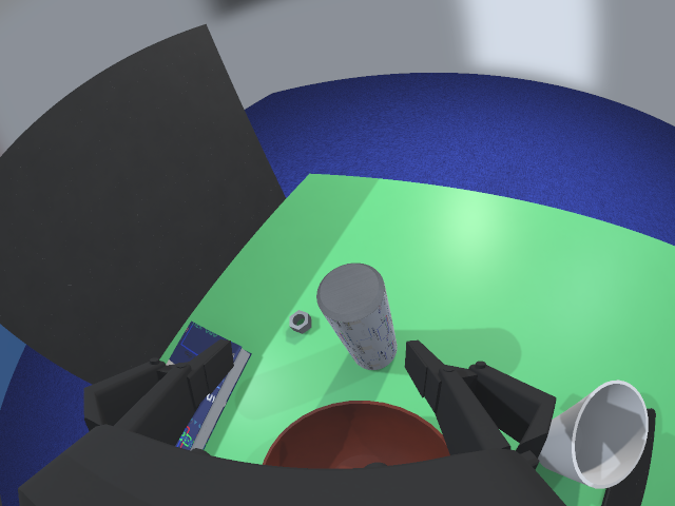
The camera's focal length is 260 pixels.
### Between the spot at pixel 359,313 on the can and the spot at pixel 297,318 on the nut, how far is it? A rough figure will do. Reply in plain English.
The distance from the spot at pixel 297,318 on the nut to the spot at pixel 359,313 on the can is 0.18 meters.

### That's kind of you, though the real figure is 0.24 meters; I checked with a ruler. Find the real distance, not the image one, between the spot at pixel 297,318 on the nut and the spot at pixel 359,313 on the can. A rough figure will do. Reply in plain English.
Measured in 3D, the distance from the spot at pixel 297,318 on the nut to the spot at pixel 359,313 on the can is 0.24 meters.

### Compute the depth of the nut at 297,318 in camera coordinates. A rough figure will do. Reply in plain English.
The nut at 297,318 sits 0.45 meters from the camera.

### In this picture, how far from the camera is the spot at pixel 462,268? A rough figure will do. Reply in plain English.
The spot at pixel 462,268 sits 0.43 meters from the camera.

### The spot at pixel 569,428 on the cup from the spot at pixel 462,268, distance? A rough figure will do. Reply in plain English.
The vector from the spot at pixel 569,428 on the cup to the spot at pixel 462,268 has a length of 0.32 meters.

